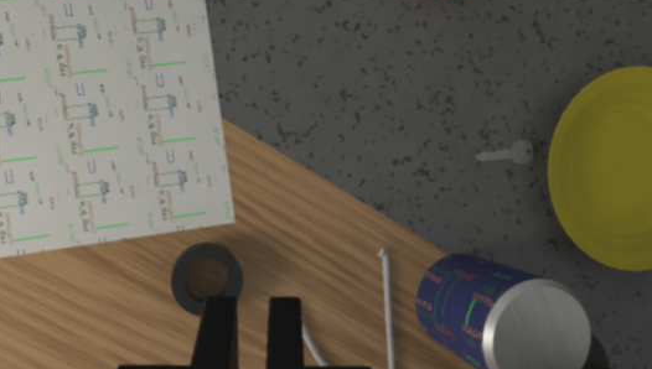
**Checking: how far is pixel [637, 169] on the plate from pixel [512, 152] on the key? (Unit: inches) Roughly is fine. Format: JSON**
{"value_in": 5}

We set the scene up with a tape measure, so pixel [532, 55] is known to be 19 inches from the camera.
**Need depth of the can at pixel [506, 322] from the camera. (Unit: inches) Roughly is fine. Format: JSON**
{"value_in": 14}

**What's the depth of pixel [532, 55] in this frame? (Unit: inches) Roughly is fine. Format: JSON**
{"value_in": 19}

